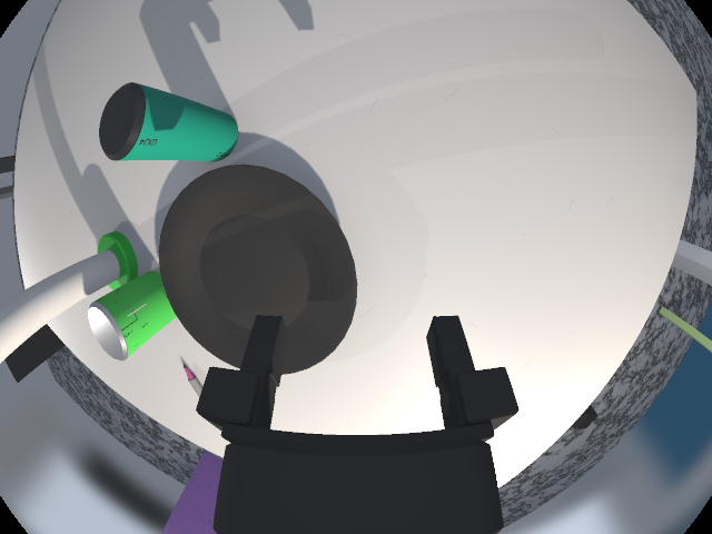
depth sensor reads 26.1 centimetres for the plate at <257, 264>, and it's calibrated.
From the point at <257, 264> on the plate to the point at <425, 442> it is 24 centimetres.
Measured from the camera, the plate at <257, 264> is 26.1 centimetres away.
